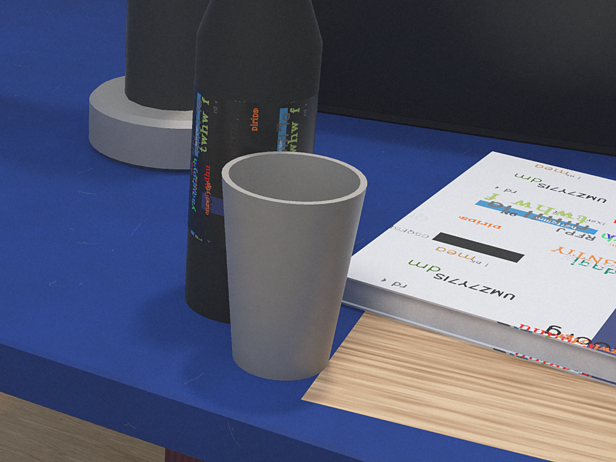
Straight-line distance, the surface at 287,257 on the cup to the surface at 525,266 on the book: 0.182 m.
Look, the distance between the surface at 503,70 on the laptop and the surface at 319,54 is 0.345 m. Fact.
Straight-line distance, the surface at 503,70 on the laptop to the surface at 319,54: 0.345 m.
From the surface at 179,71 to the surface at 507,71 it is 0.251 m.
